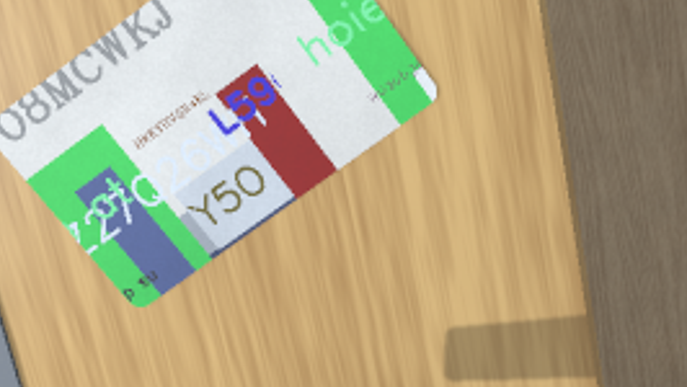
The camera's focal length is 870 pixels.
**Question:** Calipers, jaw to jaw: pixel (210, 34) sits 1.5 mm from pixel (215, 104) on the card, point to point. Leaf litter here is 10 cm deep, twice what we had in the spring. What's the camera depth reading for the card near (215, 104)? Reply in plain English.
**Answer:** Approximately 19.2 cm.

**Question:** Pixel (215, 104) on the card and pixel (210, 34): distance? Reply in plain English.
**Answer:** I think there's been a mix-up: it looks like 1.5 cm, not 1.5 mm.

